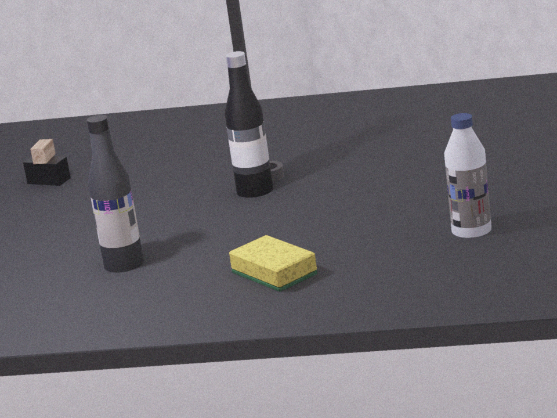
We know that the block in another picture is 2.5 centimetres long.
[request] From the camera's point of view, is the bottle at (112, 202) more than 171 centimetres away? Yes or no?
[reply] yes
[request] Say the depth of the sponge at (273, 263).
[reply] 219 centimetres
